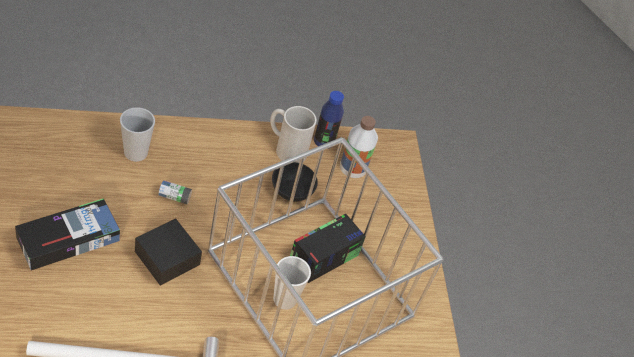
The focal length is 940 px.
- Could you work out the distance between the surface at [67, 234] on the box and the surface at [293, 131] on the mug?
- Roughly 0.51 m in a straight line.
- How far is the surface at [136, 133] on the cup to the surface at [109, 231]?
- approx 0.21 m
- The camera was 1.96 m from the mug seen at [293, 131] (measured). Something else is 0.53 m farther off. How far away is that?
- That would be 2.49 m.
